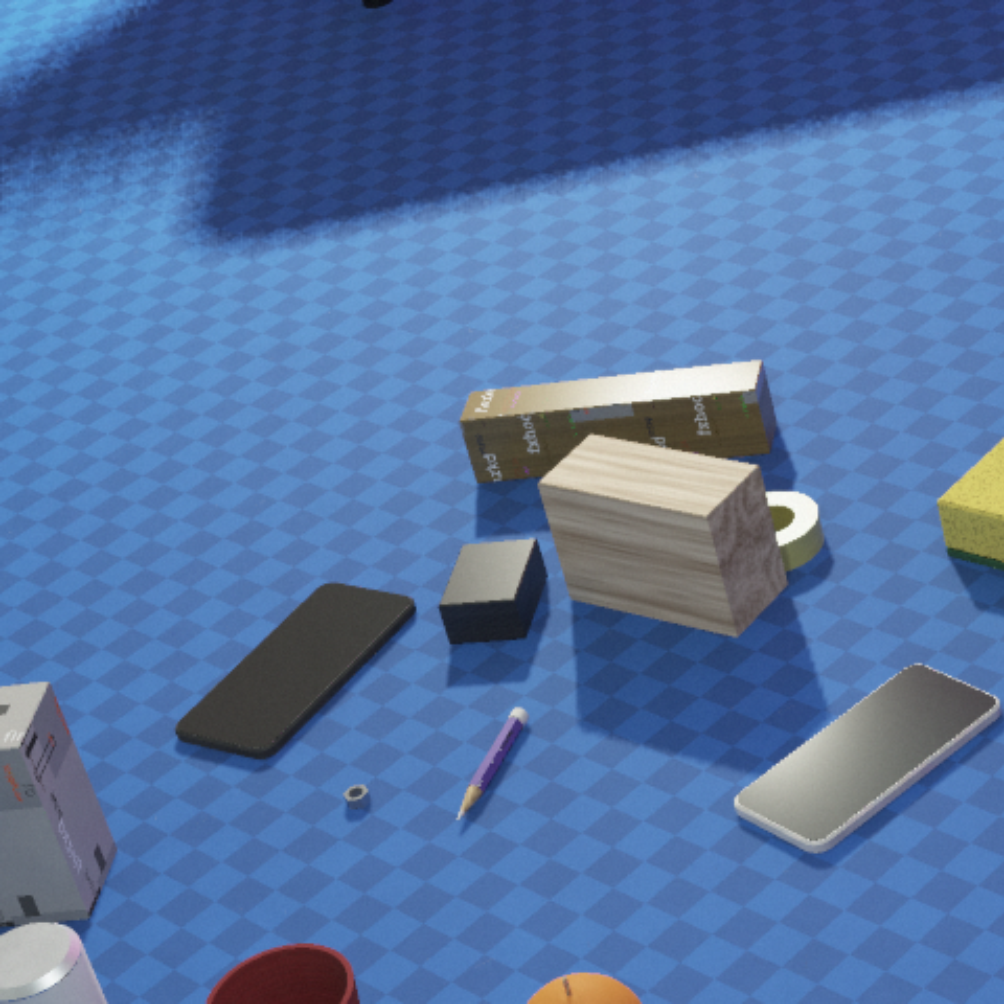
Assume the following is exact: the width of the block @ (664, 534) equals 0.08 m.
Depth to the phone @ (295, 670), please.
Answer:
1.47 m.
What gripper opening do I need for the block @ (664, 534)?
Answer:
Using the given value, 0.08 m.
